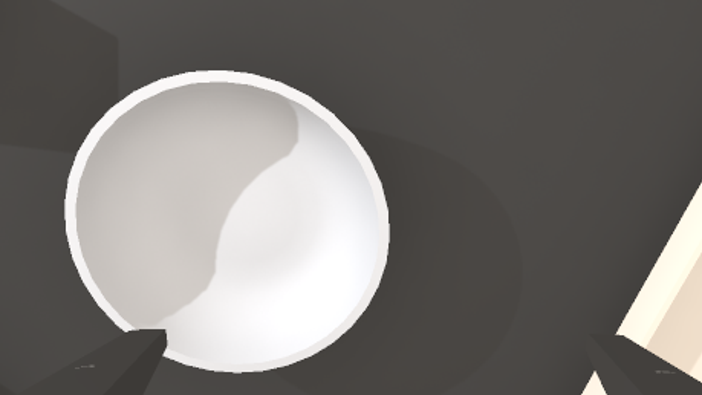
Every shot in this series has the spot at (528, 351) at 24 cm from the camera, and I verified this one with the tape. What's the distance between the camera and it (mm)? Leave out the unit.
240
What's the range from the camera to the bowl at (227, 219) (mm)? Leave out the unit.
221
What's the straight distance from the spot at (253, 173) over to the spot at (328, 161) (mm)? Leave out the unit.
28
